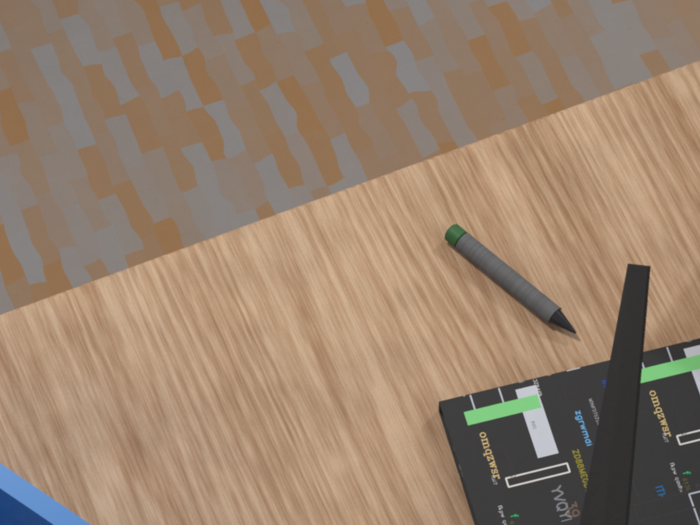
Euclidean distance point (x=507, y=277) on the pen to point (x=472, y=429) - 0.1 m
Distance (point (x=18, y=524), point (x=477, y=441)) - 0.3 m
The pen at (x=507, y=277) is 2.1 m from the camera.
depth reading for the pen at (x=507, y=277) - 2.1 m
